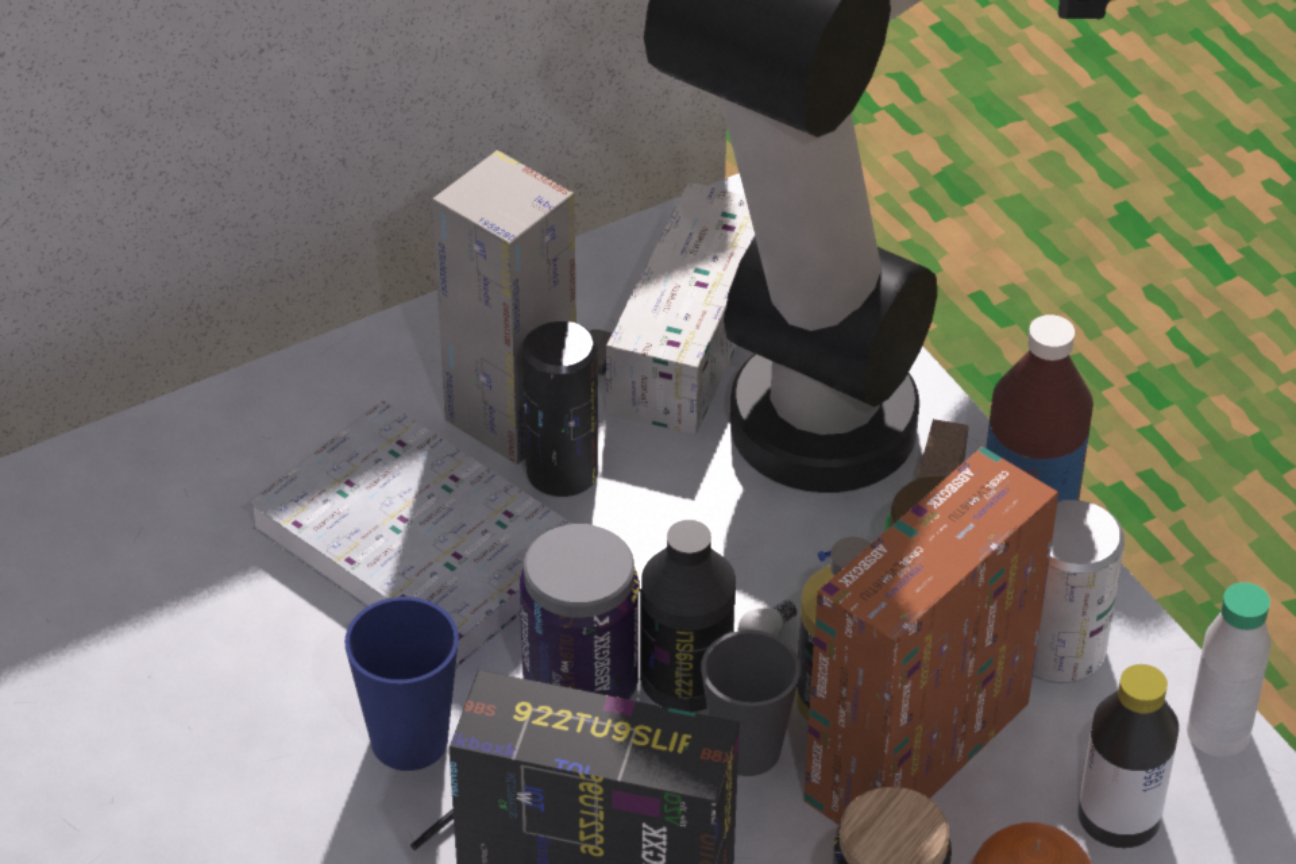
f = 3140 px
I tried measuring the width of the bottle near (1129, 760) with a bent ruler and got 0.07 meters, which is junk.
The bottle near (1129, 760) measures 0.05 meters across.
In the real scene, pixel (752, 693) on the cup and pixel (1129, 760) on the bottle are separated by 0.26 meters, point to point.
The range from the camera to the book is 2.23 meters.
